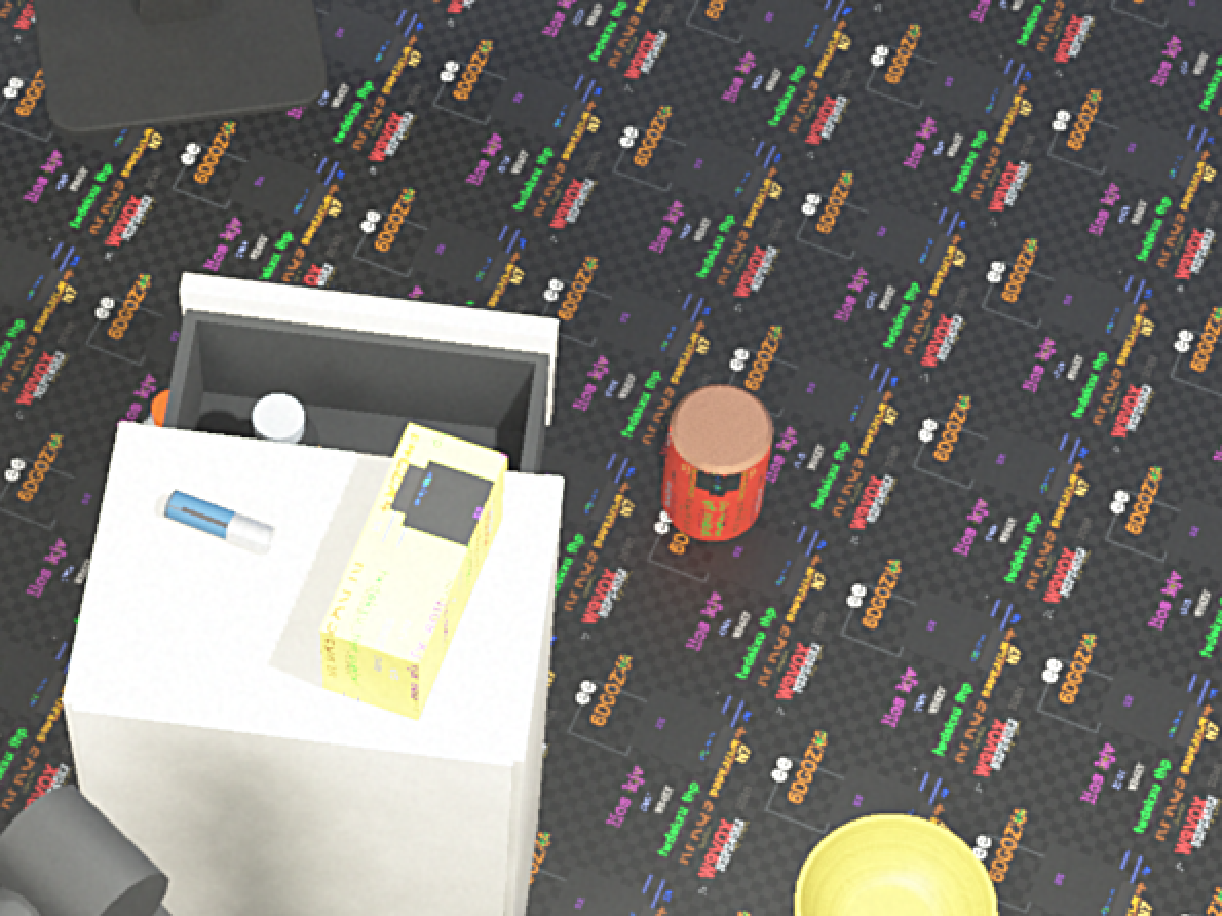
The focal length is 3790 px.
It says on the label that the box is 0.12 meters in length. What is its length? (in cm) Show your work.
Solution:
Physical size ~ 12.0 cm (given)
So the length is 12.0 cm.
